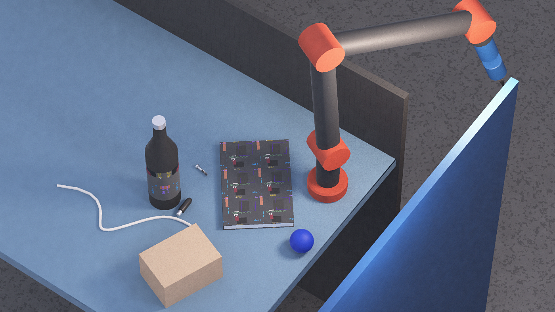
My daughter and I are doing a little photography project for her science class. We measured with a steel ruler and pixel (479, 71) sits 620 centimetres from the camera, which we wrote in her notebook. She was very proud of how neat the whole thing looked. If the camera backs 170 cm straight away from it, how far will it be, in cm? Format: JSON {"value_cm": 790}
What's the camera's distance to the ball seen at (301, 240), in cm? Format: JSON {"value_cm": 479}
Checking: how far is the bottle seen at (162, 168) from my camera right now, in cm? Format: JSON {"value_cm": 477}
